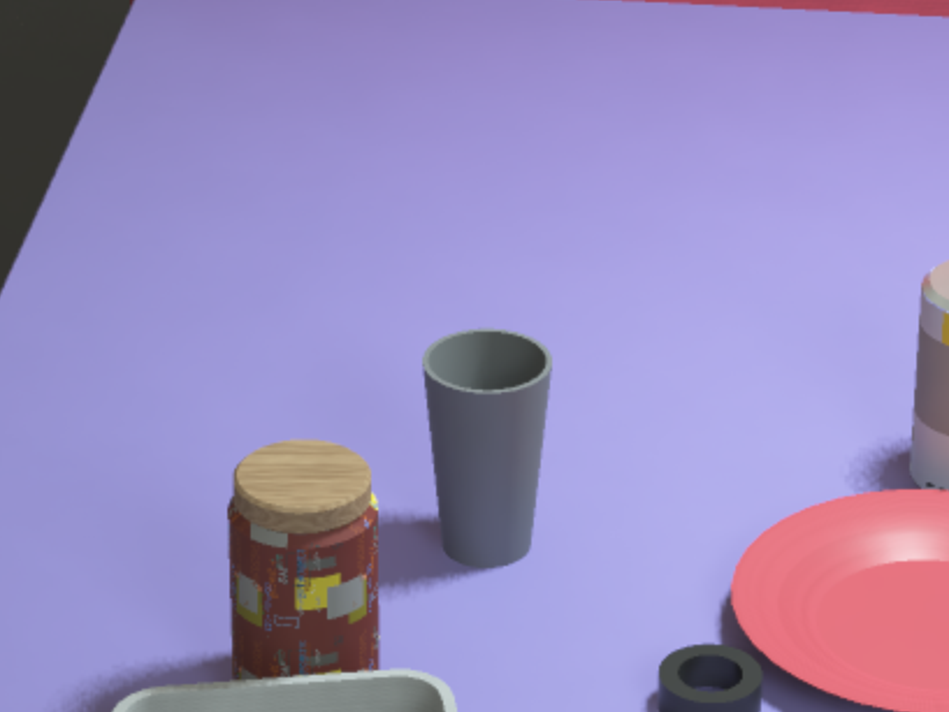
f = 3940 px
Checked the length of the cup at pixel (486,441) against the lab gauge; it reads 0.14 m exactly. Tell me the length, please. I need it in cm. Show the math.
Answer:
Actual size ≈ 14.0 cm, as given
There's nothing to calculate: the length is 14.0 cm.
